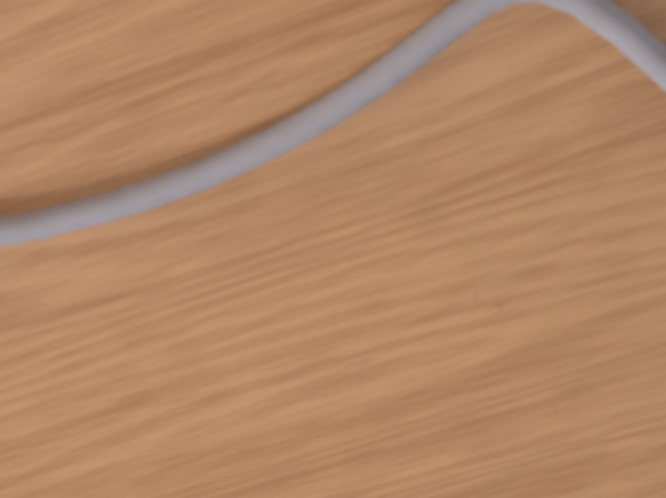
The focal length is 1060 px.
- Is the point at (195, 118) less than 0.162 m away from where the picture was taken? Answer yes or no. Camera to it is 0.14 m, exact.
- yes
